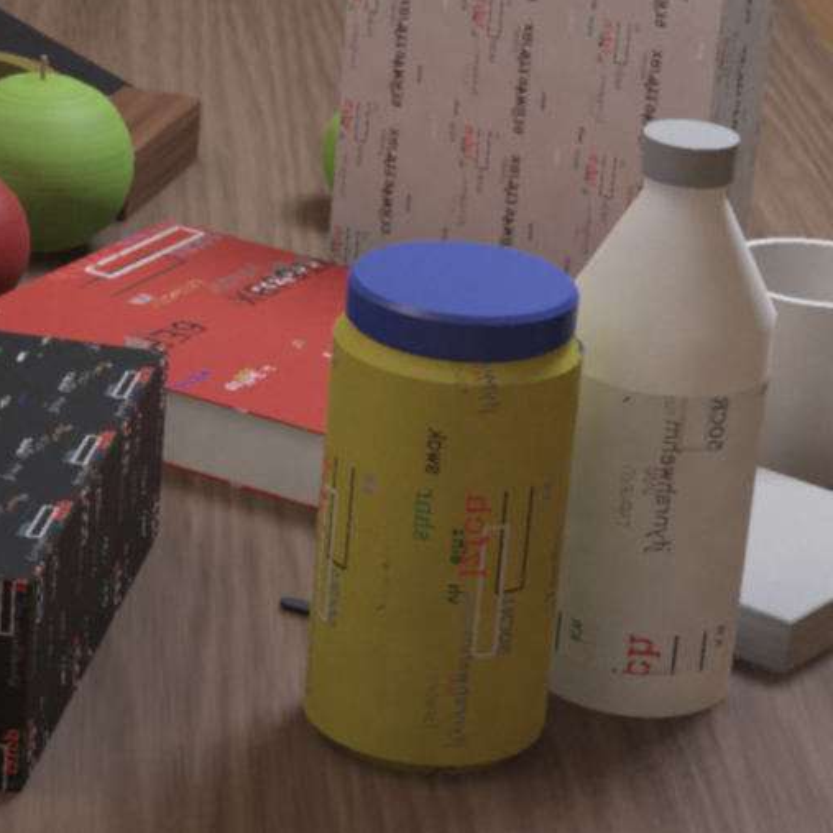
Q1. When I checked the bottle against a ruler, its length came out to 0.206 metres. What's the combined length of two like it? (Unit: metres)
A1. 0.412

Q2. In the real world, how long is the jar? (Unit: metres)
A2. 0.175

